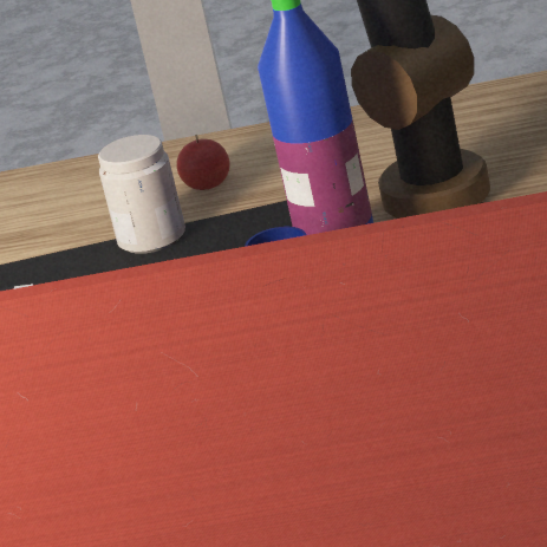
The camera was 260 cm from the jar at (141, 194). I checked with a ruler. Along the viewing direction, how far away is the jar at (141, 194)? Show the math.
Distance ≈ 260.0 cm (your figure)
Answer: 260.0 cm
